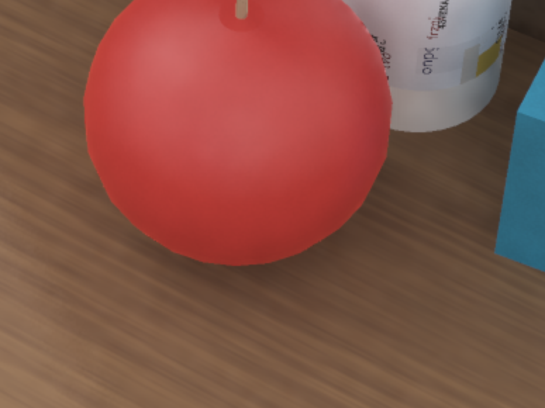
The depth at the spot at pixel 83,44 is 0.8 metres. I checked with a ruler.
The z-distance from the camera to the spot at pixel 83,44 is 0.8 metres.
